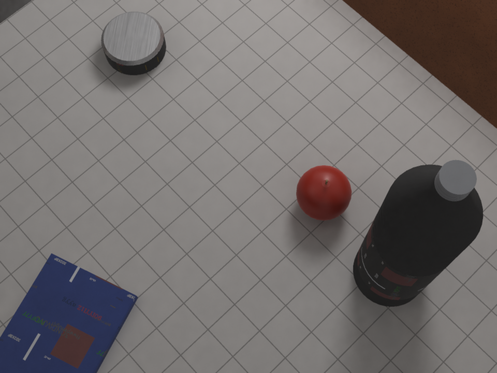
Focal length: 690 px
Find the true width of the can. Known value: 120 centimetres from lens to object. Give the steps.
Depth = 120.0 cm (as stated)
Edge pixels: (104, 53), (163, 33)
Size in the image = √((163 - 104)² + (53 - 33)²) = 62 px
Real size = depth × size in the image / focal length = 120.0 × 62 / 690 = 10.8 cm
